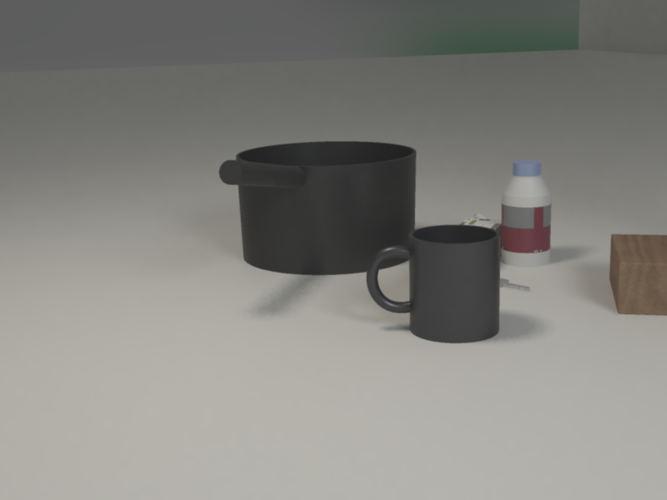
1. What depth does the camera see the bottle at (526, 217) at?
Looks like 105.8 cm.
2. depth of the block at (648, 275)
Estimated at 88.6 cm.
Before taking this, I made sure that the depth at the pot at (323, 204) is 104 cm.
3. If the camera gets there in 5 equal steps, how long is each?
That comes to 20.8 cm.
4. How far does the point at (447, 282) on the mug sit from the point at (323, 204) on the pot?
I get 25.1 cm.
